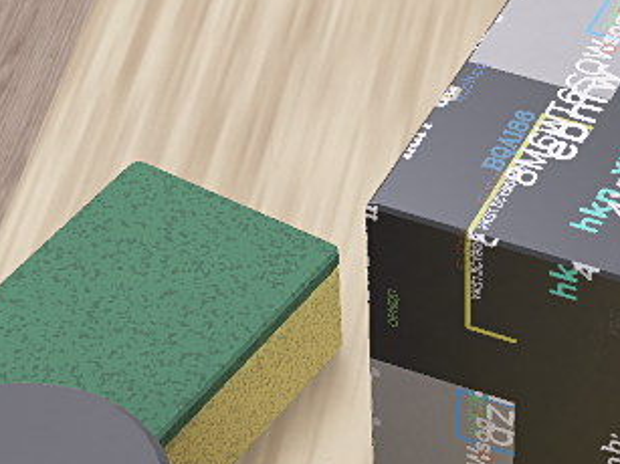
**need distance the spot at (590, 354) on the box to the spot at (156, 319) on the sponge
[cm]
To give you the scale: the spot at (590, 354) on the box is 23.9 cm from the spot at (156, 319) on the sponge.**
23.9 cm

